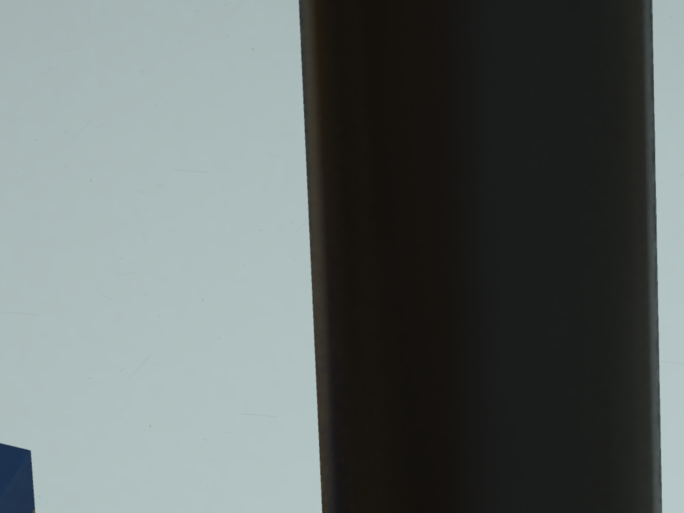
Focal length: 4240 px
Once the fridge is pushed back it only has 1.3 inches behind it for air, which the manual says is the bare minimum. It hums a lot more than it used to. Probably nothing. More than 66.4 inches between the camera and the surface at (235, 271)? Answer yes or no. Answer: Yes
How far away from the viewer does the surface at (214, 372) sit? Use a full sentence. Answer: Relative to the camera, the surface at (214, 372) sits at a depth of 96.8 inches.
